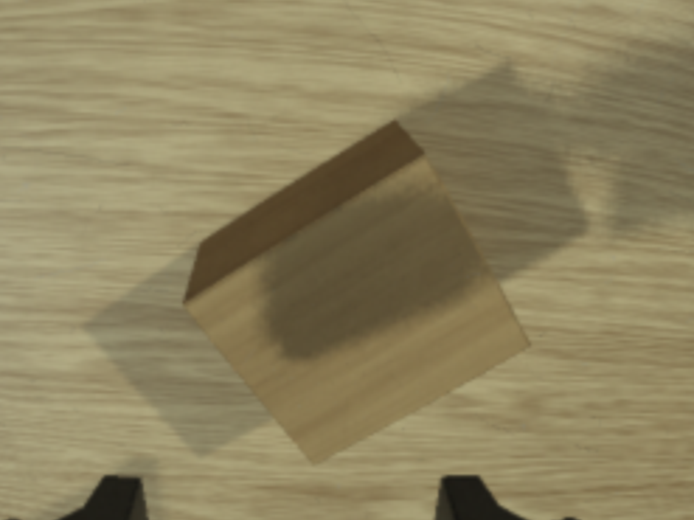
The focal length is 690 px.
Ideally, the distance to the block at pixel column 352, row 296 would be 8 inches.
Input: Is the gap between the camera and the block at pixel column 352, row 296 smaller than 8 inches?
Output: Yes
